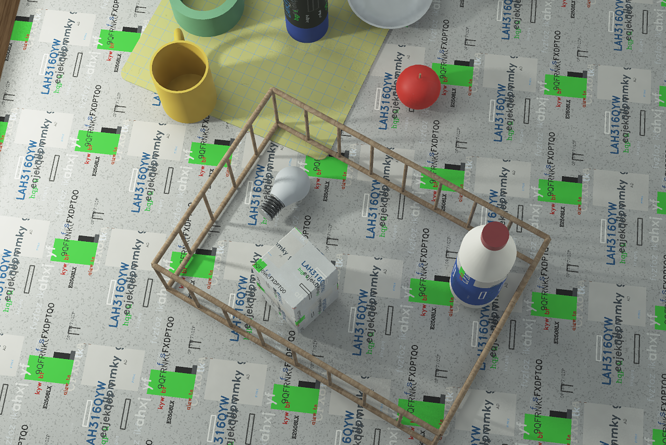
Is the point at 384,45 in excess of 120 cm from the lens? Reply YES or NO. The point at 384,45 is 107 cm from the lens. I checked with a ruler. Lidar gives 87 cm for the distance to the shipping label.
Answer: NO
